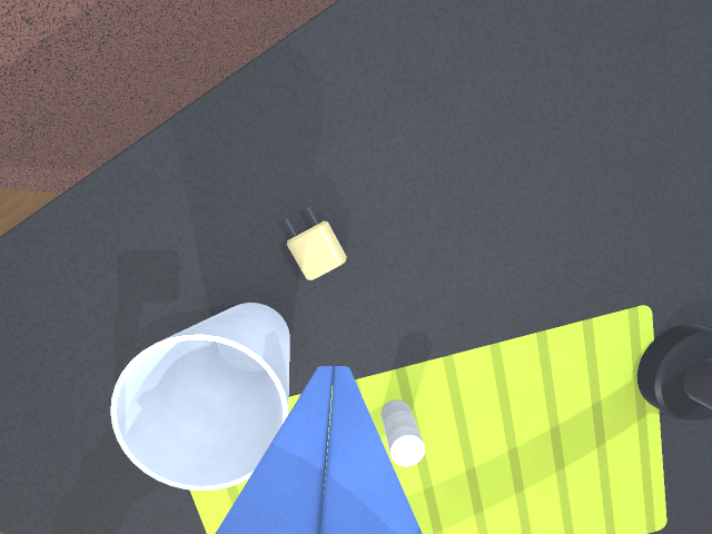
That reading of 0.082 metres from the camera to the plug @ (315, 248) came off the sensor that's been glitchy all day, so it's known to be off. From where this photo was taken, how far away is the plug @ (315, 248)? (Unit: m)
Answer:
0.235
